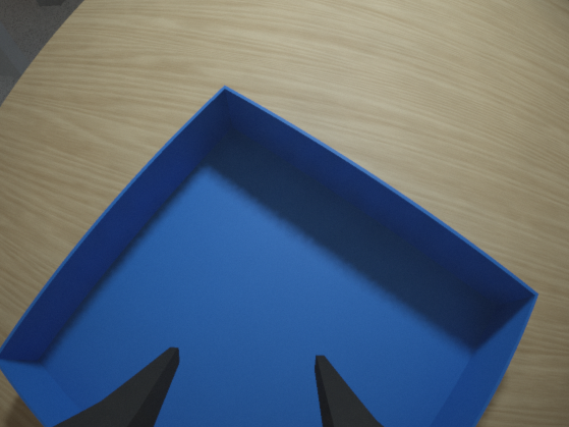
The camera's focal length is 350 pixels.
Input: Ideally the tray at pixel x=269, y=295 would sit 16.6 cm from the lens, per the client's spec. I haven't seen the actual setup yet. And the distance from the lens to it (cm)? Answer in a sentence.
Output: The camera sees the tray at pixel x=269, y=295 at a depth of 21 cm.
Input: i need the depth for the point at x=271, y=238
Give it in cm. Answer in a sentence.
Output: The camera is separated from the point at x=271, y=238 by 22.3 cm.
